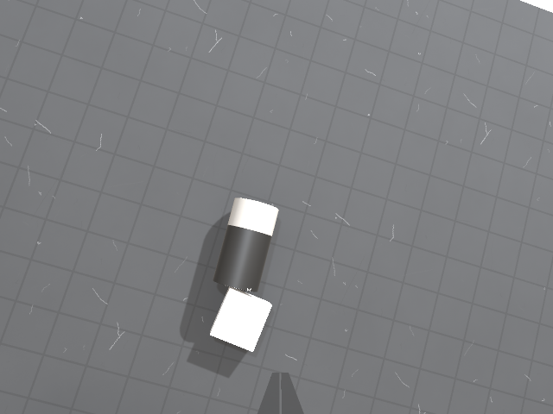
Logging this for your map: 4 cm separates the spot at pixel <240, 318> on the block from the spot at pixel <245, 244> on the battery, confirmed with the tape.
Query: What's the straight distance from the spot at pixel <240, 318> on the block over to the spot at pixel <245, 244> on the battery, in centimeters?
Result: 4 cm
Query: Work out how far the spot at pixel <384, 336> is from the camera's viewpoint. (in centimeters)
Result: roughly 24 cm
